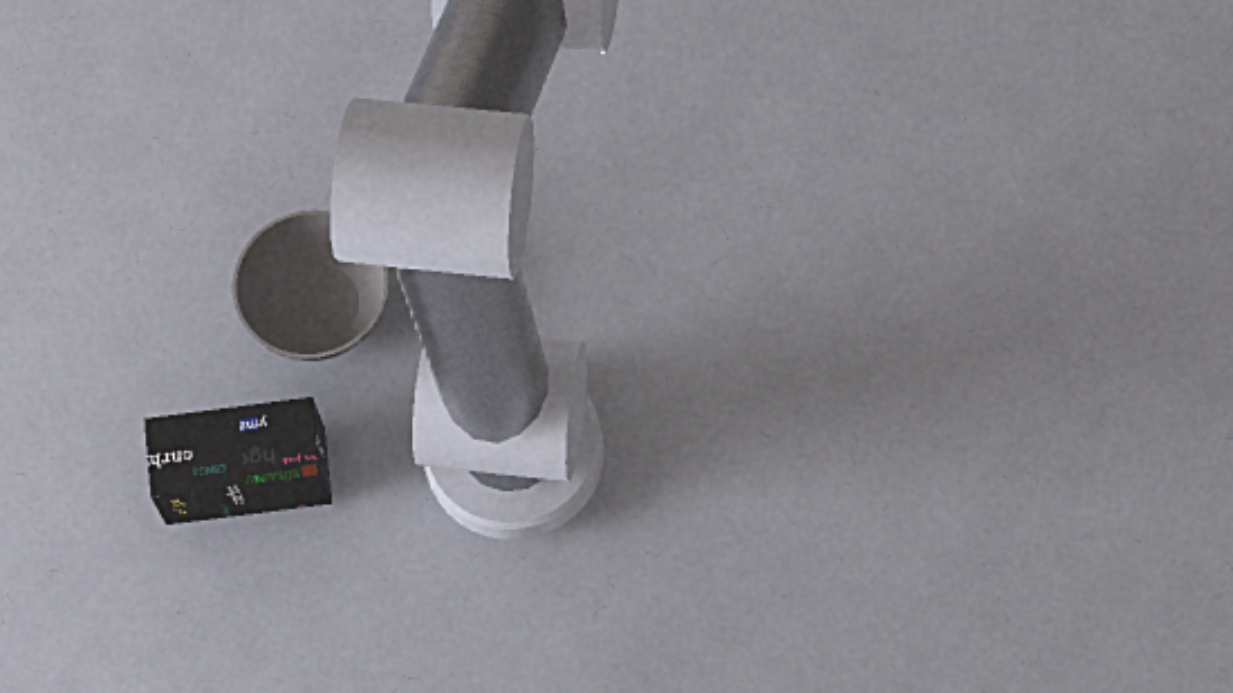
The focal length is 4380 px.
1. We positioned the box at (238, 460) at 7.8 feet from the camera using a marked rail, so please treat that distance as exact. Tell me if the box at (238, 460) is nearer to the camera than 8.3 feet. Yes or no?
yes
